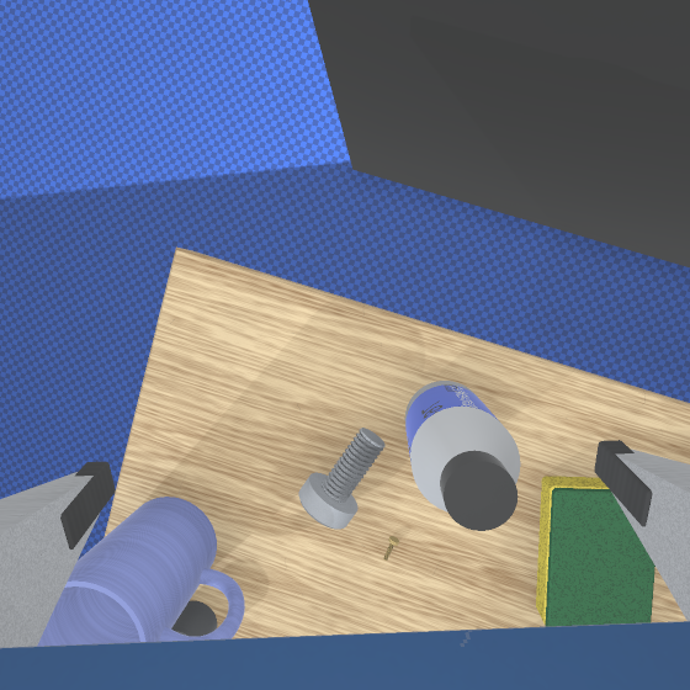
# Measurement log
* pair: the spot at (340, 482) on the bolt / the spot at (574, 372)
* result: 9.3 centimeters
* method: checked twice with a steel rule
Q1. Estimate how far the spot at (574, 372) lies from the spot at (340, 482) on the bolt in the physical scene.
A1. 9.3 centimeters

